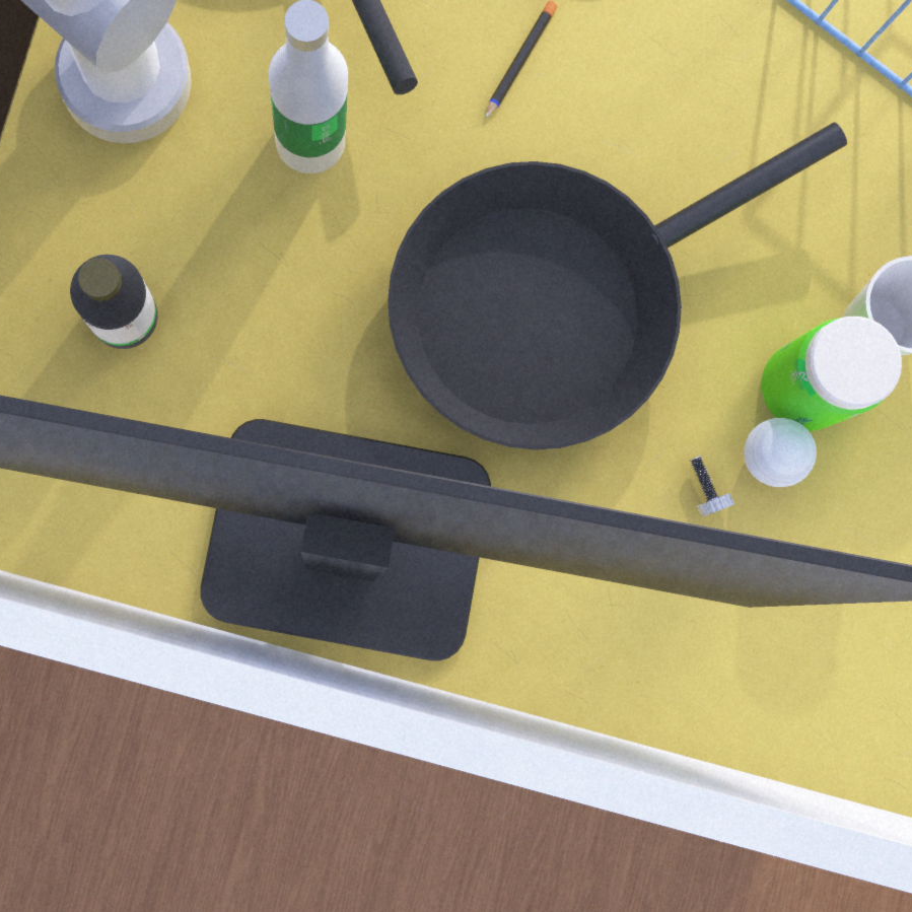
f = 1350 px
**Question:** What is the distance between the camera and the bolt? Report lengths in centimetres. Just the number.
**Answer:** 111.4

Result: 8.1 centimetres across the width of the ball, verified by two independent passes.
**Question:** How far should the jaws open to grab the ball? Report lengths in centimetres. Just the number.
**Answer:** 8.1

